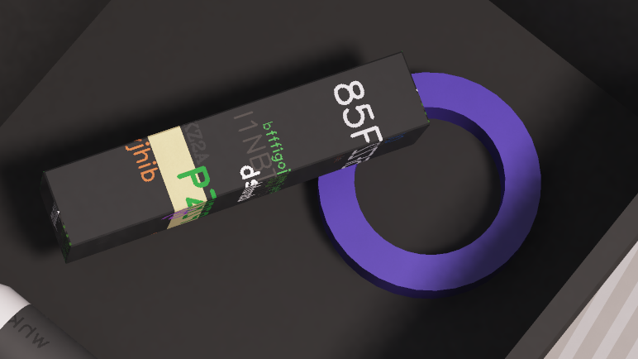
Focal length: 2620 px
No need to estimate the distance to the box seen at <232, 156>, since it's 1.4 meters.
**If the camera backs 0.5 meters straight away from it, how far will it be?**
1.9 meters

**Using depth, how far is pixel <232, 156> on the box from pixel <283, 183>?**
0.04 meters

